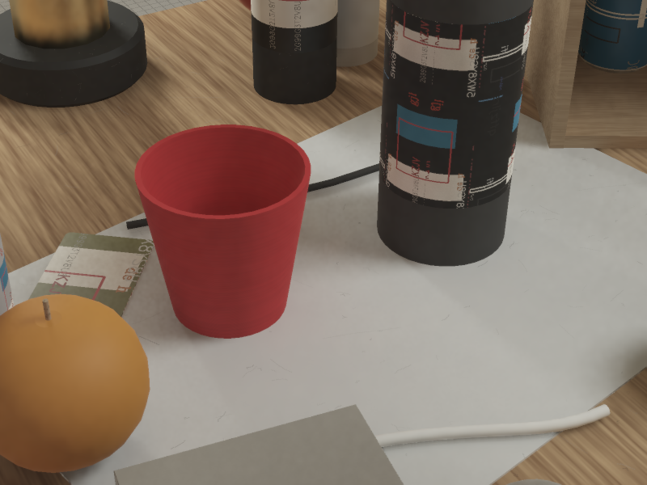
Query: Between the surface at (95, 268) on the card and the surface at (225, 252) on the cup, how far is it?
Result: 12.3cm
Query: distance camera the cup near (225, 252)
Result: 56cm
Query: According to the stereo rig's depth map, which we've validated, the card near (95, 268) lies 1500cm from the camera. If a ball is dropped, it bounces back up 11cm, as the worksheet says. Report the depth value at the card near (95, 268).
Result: Roughly 65.2cm. The 1500cm figure must have the wrong number or unit.
